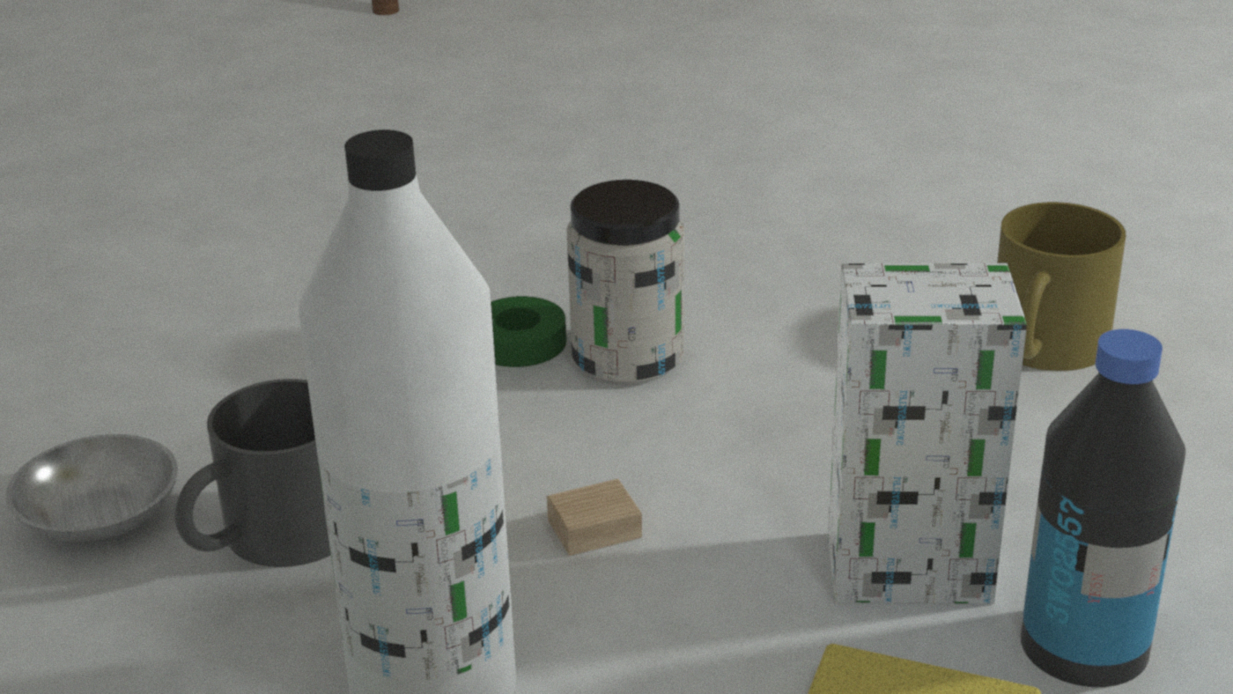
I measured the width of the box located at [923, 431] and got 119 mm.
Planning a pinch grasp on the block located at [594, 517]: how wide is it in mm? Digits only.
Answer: 64
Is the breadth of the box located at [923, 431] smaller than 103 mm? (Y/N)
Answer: N
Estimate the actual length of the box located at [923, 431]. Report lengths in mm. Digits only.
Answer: 243
